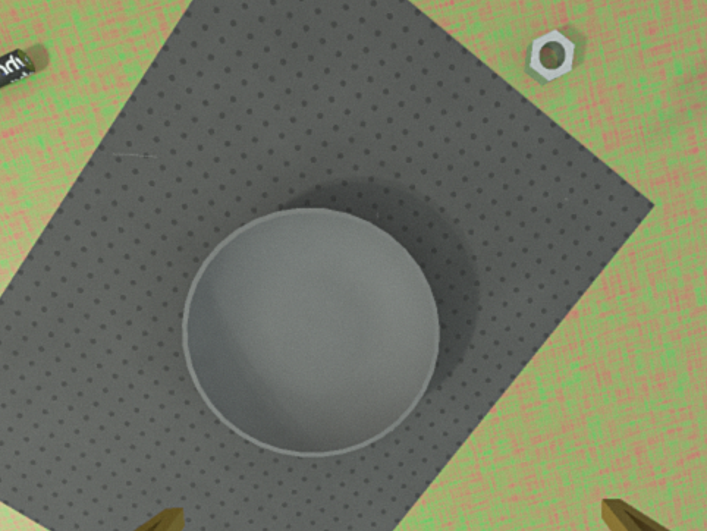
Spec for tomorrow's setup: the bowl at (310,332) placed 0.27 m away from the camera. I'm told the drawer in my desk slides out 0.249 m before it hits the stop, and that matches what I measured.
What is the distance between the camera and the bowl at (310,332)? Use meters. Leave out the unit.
0.356

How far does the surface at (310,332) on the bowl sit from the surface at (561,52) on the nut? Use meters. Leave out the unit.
0.24

